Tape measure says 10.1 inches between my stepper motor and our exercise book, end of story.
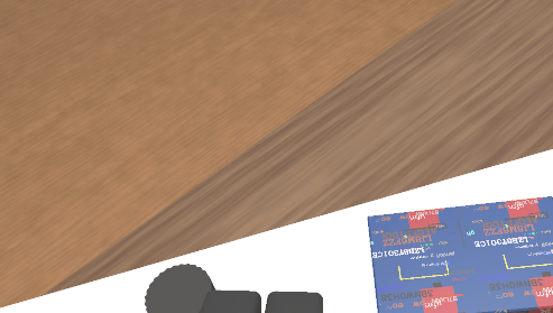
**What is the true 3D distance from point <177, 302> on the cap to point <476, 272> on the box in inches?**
5.6

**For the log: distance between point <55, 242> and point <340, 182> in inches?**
47.8

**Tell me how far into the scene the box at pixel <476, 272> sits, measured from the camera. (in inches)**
11.4

